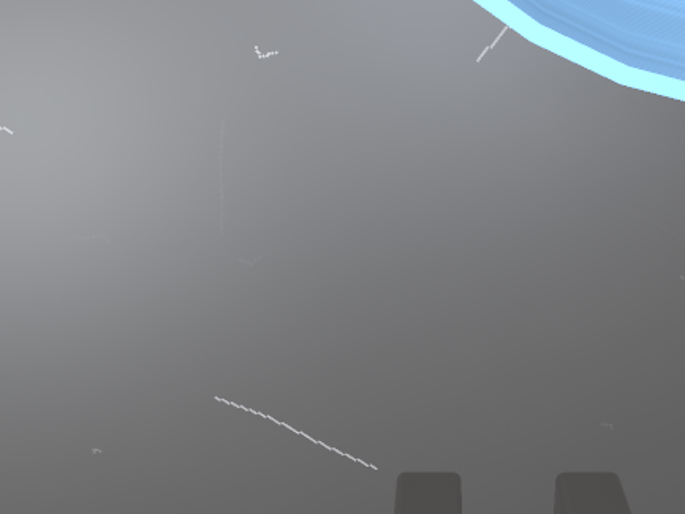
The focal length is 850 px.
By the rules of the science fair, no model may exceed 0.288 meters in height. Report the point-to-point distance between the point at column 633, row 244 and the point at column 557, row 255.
about 0.018 meters
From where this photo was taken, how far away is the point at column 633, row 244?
about 0.192 meters
